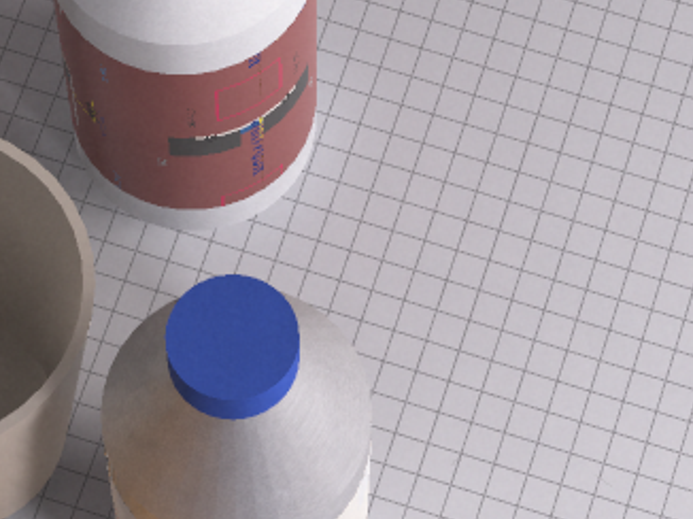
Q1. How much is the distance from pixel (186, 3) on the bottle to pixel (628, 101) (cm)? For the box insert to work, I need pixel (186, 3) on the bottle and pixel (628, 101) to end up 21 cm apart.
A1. 18 cm

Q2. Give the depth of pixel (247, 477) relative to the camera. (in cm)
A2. 78 cm

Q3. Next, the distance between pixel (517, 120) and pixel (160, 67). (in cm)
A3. 15 cm

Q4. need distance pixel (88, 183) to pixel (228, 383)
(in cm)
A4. 21 cm

